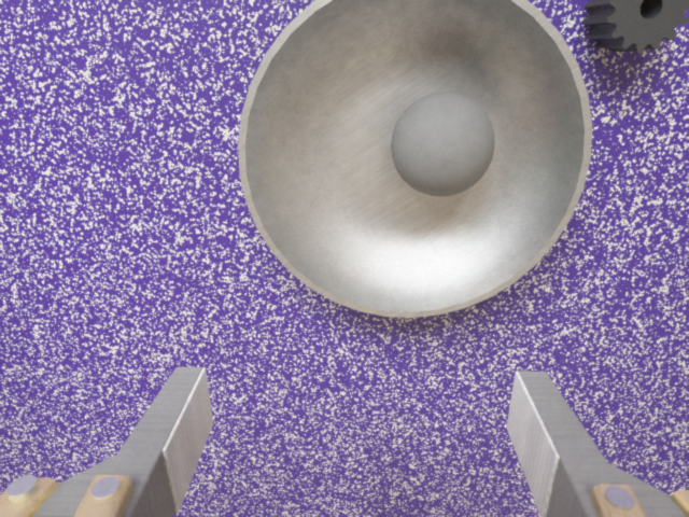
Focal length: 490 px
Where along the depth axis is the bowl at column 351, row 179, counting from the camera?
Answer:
The depth is 9.2 inches.
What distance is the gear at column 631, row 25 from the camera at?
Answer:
Estimated at 7.3 inches.
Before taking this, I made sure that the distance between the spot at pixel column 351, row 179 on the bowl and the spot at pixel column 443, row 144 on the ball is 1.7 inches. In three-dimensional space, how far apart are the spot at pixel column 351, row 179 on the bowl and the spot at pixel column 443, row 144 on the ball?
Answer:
Straight line: 1.7 inches.
